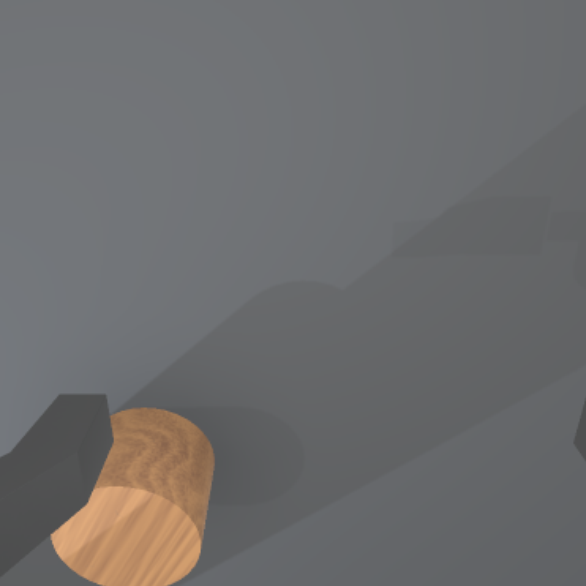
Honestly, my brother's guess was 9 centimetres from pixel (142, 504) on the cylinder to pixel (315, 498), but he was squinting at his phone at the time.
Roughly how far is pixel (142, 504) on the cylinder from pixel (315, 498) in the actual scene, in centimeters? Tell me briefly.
Close to 7.5 cm.
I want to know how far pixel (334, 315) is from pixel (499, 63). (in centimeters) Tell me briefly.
About 8.6 cm apart.
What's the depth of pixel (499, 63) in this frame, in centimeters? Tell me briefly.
Around 14.7 cm.
